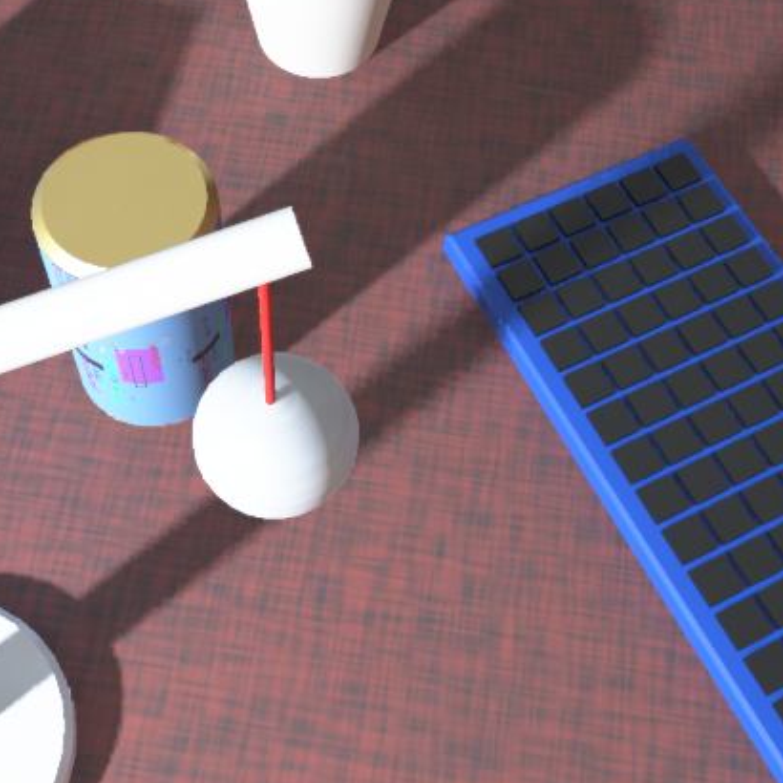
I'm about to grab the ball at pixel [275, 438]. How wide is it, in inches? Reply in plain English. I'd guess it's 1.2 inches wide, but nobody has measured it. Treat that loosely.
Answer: I'd put it at 1.6 inches.
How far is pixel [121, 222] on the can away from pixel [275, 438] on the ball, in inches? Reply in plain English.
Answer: Roughly 6.6 inches.
